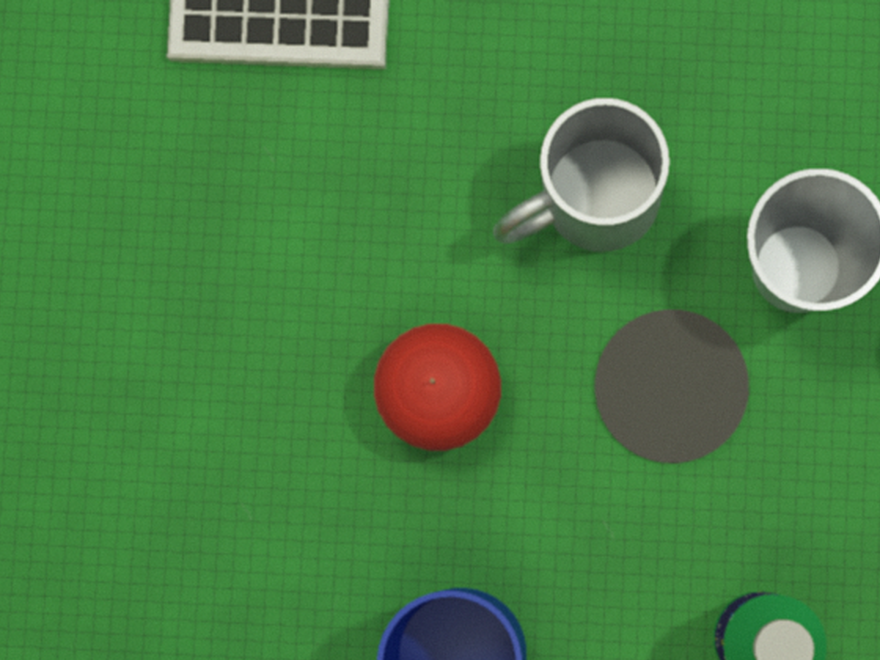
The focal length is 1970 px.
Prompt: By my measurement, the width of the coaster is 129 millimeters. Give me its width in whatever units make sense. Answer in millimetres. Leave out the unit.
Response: 129

